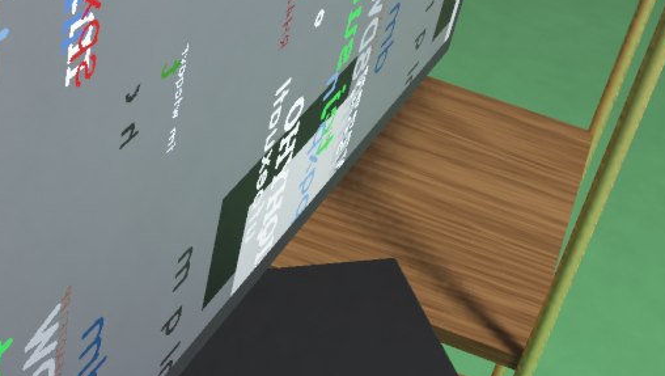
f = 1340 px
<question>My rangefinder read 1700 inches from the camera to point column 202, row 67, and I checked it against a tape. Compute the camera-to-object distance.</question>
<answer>Roughly 12.4 inches. The 1700 inches figure must have the wrong number or unit.</answer>
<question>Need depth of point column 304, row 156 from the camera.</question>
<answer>Approximately 17.1 inches.</answer>
